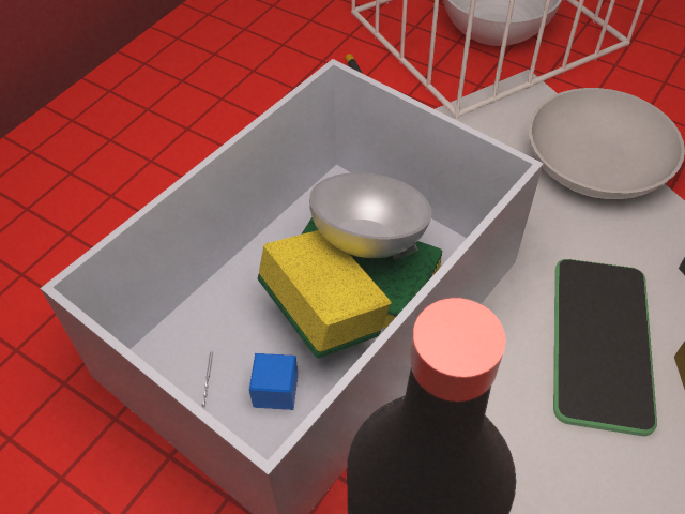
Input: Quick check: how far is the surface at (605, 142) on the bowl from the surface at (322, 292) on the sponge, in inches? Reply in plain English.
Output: Going straight from the surface at (605, 142) on the bowl to the surface at (322, 292) on the sponge covers 14.3 inches.
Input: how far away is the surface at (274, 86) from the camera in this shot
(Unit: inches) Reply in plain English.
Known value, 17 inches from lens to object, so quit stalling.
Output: The depth at the surface at (274, 86) is 17 inches.
